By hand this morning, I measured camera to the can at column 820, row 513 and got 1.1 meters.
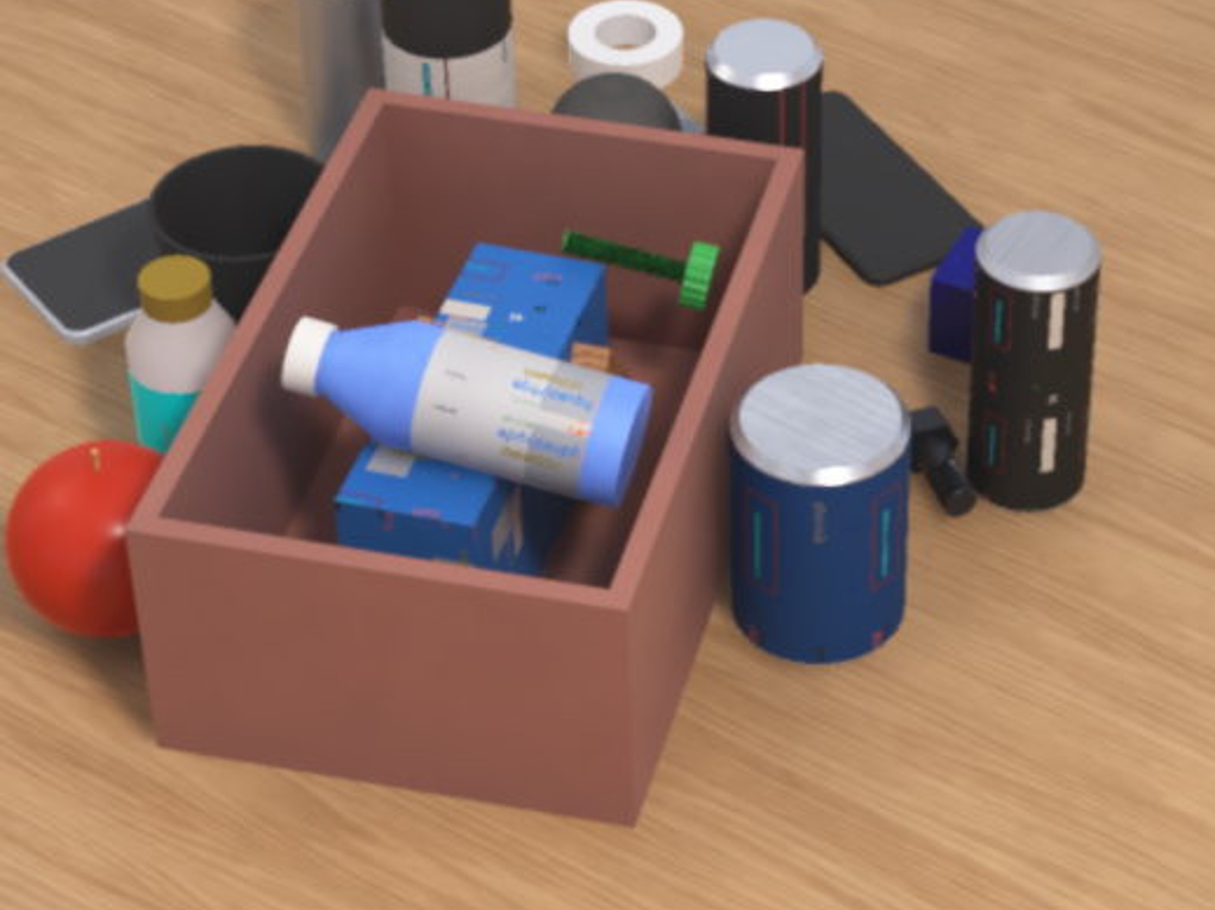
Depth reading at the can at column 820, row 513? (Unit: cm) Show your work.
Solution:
Depth ≈ 110.0 cm, as given
There's nothing to calculate: the depth is 110.0 cm.
